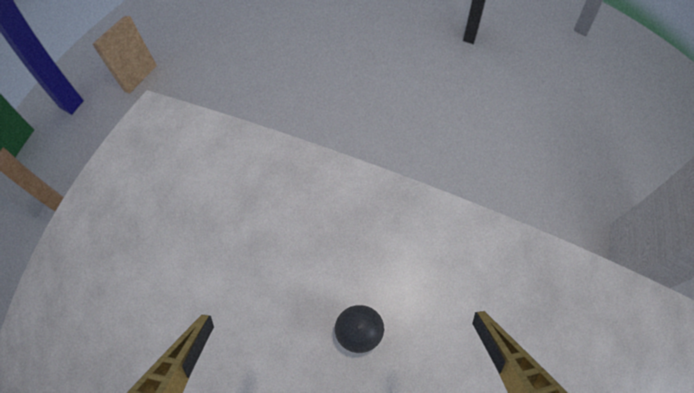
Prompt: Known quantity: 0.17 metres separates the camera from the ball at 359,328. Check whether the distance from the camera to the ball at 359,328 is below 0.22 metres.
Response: Yep.

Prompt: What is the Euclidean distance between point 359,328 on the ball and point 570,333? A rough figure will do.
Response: I get 0.17 metres.

